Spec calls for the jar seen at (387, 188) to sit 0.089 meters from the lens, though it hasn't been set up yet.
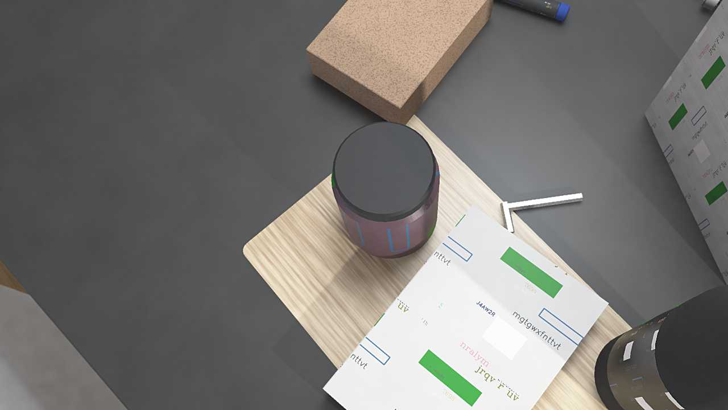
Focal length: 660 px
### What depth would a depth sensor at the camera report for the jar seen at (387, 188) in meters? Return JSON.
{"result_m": 0.487}

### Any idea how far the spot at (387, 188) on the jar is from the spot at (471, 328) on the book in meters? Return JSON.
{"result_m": 0.137}

